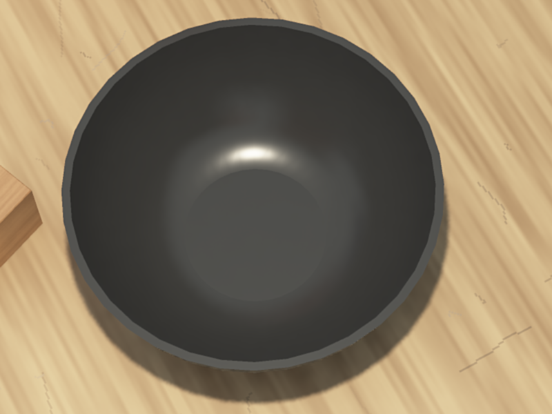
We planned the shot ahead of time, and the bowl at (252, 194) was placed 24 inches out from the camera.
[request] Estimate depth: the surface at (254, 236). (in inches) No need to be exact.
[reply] 24 inches
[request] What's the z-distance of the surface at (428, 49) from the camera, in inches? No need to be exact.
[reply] 25 inches
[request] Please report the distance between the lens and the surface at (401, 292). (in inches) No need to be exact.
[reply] 22 inches
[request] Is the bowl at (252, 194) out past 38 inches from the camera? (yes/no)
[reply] no
